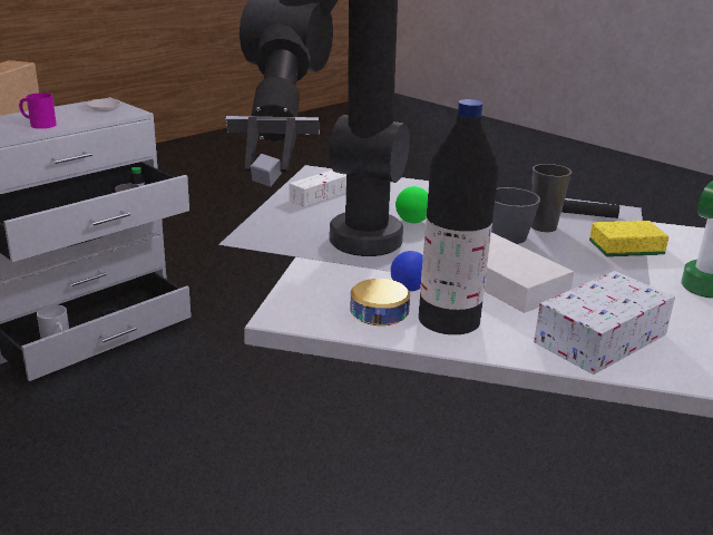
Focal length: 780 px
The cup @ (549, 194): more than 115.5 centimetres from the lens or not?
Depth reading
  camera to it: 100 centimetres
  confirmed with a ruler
no
